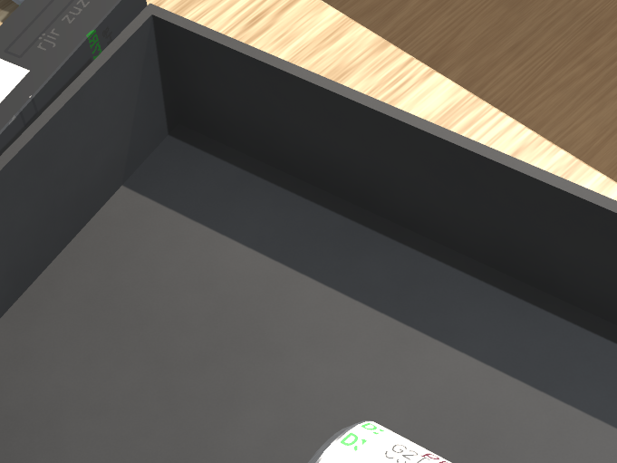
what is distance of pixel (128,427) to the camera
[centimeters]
67.1 centimeters

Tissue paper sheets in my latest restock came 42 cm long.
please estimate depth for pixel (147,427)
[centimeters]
67 centimeters

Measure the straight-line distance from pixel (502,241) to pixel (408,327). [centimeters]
5.3 centimeters

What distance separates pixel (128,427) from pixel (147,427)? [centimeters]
0.8 centimeters

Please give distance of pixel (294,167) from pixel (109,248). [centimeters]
9.1 centimeters

